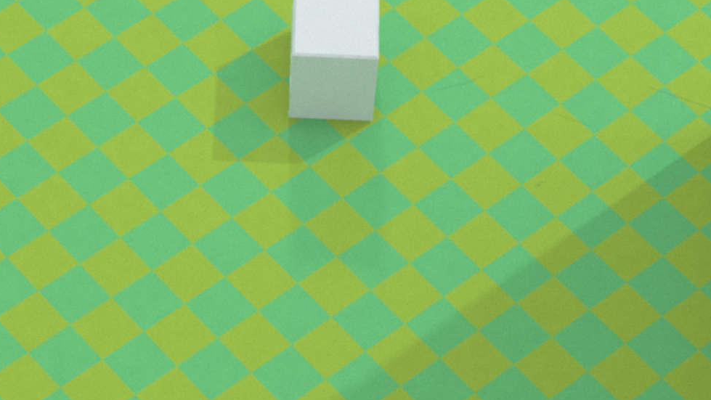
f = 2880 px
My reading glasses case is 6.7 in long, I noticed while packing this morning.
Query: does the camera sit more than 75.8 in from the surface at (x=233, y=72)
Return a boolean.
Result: False
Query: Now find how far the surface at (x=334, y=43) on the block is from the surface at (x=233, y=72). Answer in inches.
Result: Approximately 2.3 in.
